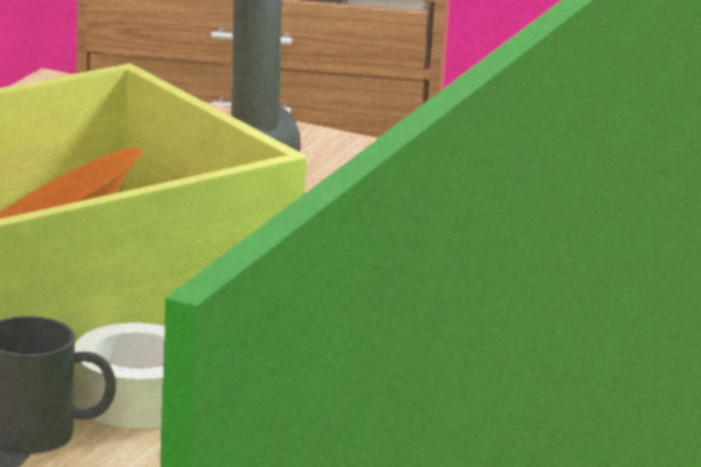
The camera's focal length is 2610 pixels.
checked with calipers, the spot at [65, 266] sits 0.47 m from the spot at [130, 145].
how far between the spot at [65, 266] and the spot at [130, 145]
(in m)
0.47 m

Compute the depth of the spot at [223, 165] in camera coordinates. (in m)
3.16 m

